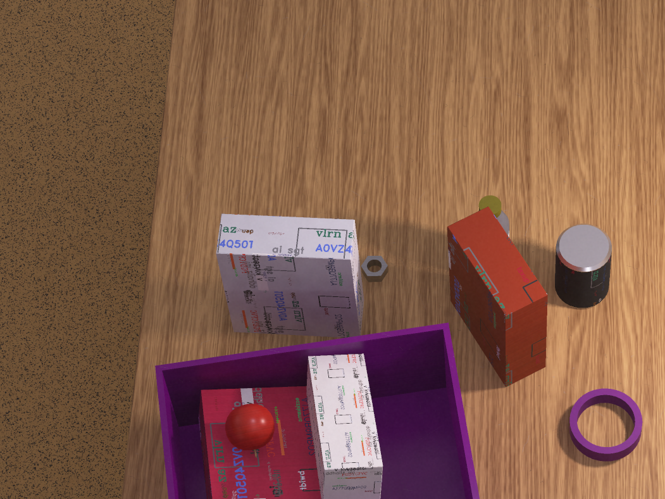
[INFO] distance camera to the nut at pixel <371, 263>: 3.11 metres
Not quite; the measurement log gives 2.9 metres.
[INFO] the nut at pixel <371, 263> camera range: 2.9 metres
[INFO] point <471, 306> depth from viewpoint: 2.78 metres
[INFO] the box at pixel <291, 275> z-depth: 2.73 metres
